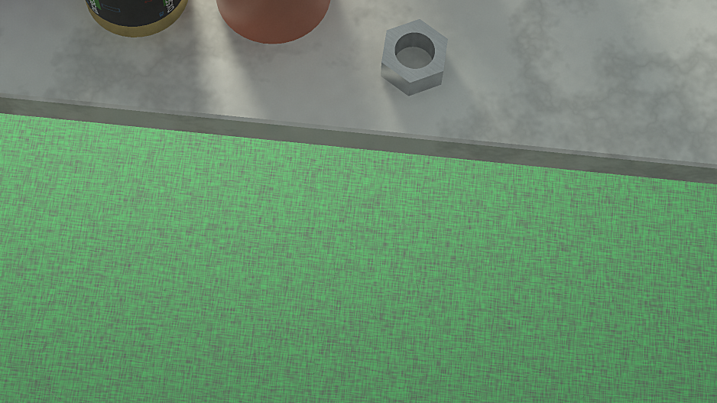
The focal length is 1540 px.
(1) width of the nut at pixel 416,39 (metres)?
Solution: 0.038 metres.
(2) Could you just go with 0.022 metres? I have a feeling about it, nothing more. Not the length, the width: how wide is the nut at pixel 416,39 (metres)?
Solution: 0.038 metres.
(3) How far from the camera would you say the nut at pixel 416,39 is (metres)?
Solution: 0.963 metres.
